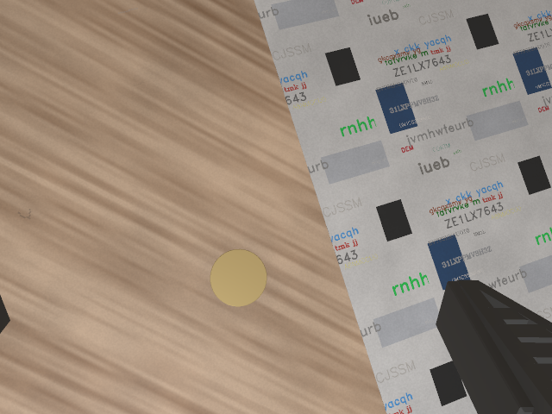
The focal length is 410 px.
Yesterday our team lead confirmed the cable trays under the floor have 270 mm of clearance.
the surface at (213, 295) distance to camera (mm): 176
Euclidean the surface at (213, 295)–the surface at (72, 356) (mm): 60
